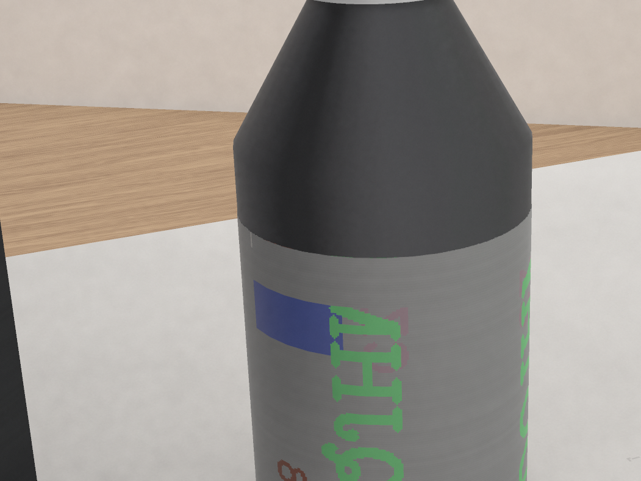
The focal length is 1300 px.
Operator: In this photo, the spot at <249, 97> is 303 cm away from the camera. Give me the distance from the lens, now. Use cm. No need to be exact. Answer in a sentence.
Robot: Relative to the camera, the spot at <249, 97> sits at a depth of 303 cm.
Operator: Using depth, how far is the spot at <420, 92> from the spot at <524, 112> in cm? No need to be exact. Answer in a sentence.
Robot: A string stretched from the spot at <420, 92> to the spot at <524, 112> would measure 269 cm.
